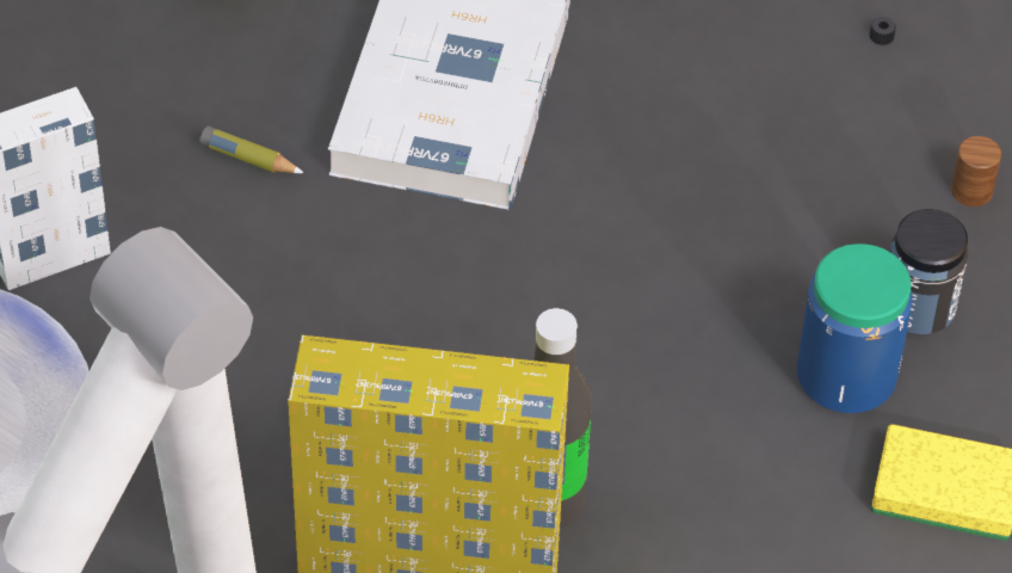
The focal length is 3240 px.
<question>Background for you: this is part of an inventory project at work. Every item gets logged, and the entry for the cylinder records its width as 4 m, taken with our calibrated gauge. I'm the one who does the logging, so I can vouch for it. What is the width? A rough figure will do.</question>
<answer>That 4 m doesn't fit this picture. I'd estimate 4 centimetres.</answer>
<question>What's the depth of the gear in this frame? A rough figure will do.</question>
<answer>287 centimetres</answer>
